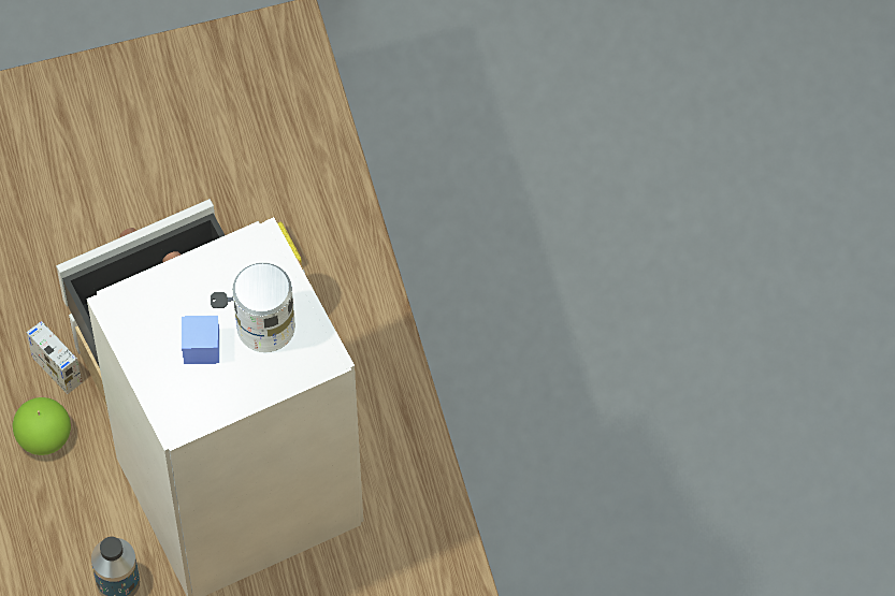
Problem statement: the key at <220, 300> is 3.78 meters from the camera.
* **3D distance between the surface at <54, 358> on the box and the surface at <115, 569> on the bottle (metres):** 0.25
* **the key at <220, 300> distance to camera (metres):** 3.78
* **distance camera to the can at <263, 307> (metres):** 3.68
